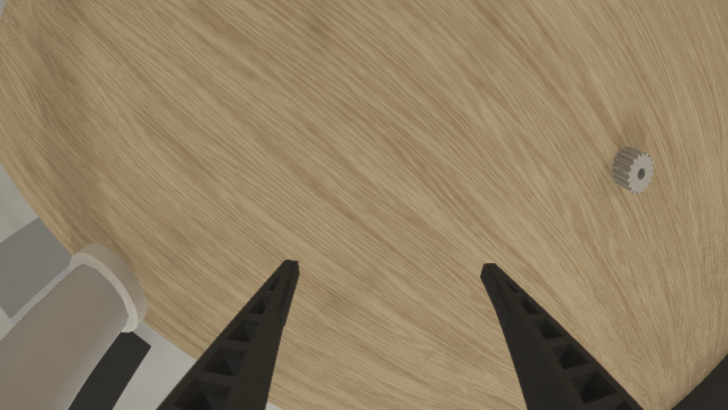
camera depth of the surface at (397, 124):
16.6 centimetres.
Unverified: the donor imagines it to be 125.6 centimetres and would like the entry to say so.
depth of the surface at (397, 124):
16.6 centimetres.
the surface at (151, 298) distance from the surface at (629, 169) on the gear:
38.5 centimetres.
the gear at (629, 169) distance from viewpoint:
15.3 centimetres.
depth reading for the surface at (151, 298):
22.5 centimetres.
